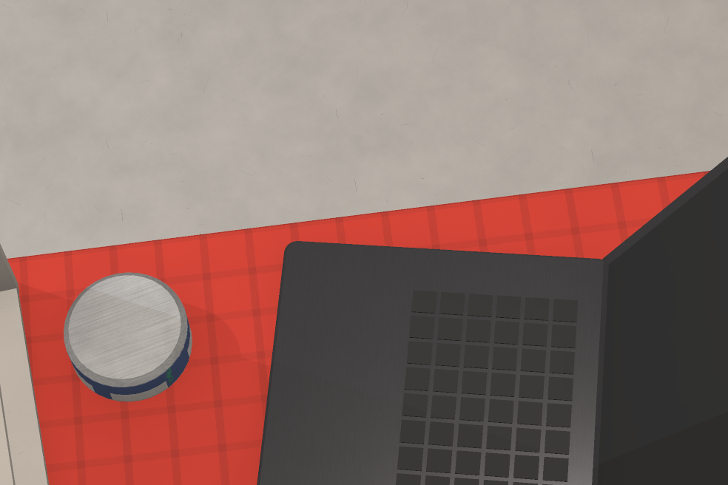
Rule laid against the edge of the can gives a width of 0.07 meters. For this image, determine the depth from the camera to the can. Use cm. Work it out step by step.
Actual span ≈ 7.0 cm, as given
Opposite edges: (68, 355), (187, 319)
Apparent span = √((187 - 68)² + (355 - 319)²) = 124 px
Focal length ≈ 2210 px
Depth = focal length × actual span / apparent span = 2210 × 7.0 / 124 = 124.8 cm
